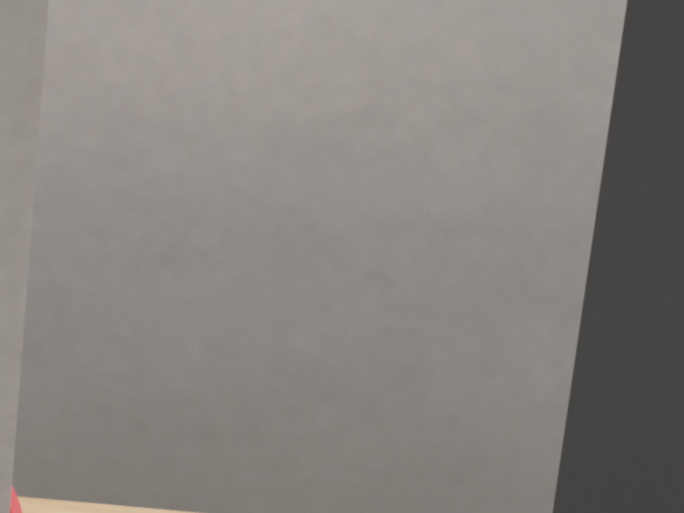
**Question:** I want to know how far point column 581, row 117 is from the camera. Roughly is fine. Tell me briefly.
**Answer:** Estimated at 88 cm.

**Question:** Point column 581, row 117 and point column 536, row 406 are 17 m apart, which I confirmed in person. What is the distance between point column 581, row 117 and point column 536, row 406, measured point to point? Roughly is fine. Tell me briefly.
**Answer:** That 17 m doesn't fit this picture. I'd estimate 17 cm.

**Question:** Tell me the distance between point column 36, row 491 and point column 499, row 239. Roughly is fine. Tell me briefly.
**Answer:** It comes to 27 cm.

